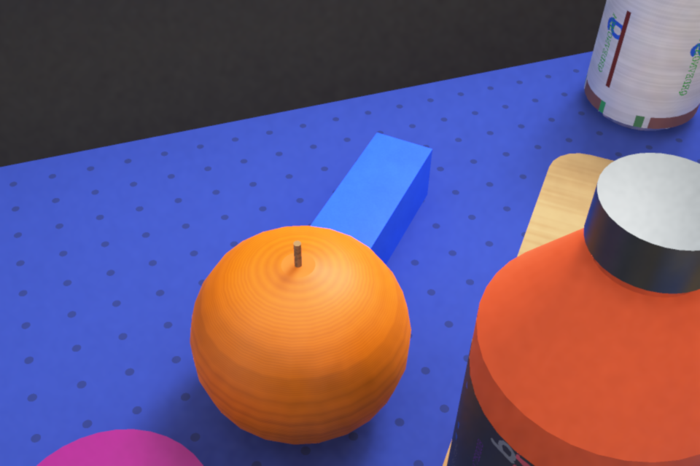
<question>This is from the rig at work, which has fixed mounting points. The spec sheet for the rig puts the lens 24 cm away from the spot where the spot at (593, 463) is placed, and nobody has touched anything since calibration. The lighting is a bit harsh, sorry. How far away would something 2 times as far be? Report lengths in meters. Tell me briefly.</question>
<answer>That comes to 0.48 m.</answer>
